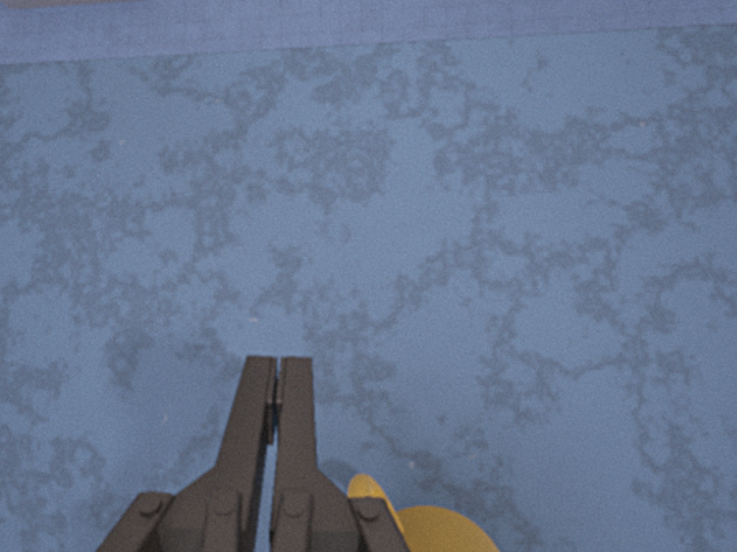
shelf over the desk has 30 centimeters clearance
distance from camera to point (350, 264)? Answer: around 26 centimeters
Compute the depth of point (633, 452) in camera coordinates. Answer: around 25 centimeters
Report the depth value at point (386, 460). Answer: around 25 centimeters
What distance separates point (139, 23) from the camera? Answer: around 121 centimeters
